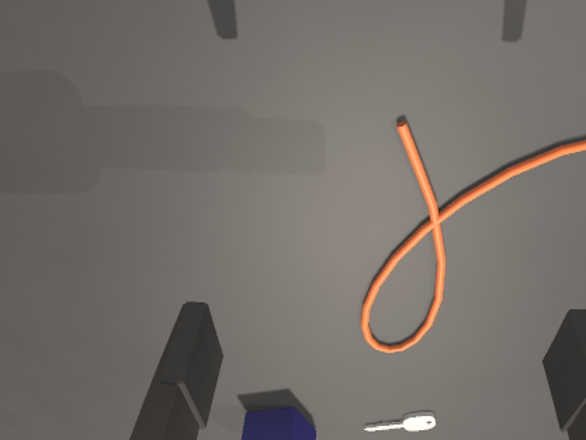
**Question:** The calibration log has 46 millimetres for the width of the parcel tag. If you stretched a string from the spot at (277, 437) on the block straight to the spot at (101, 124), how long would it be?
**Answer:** 228 millimetres

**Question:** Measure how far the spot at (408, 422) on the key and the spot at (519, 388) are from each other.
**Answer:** 84 millimetres

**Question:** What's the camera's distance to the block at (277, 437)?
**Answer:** 292 millimetres

